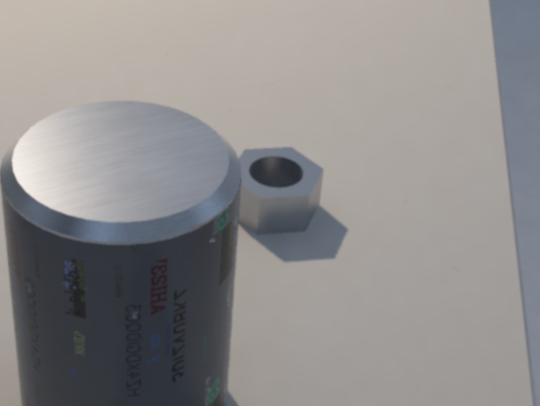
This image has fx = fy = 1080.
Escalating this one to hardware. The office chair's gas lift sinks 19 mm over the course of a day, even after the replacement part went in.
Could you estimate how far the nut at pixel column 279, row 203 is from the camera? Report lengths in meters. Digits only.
0.477
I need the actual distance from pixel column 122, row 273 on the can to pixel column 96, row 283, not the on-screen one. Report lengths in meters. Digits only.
0.009
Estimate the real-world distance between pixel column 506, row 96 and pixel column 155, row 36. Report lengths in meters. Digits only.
1.846
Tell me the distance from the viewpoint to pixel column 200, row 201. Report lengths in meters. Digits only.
0.318
